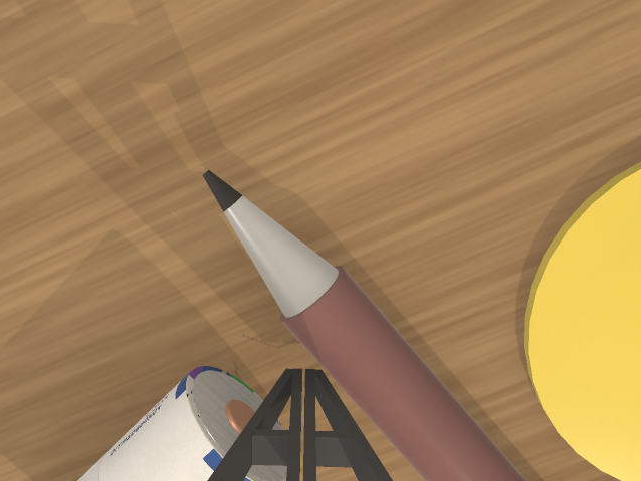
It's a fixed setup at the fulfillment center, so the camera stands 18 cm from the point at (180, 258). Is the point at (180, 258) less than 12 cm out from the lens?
no
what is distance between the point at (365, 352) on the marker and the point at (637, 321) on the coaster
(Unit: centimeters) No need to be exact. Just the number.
7
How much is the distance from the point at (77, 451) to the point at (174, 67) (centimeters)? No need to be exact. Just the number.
11
